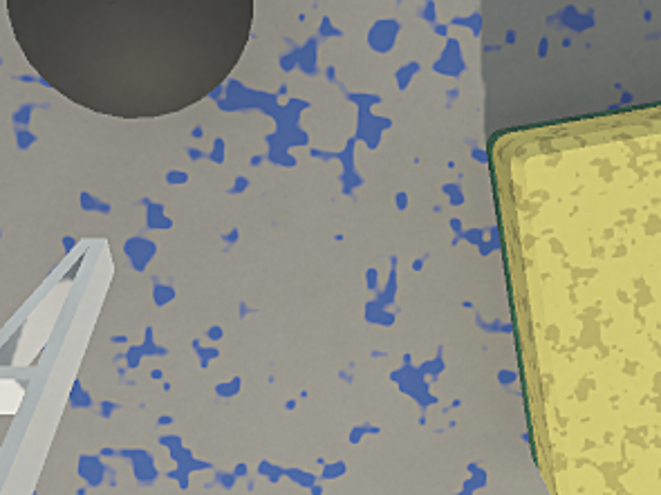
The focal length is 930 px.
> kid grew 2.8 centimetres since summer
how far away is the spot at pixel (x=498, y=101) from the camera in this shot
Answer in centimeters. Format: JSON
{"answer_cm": 18.4}
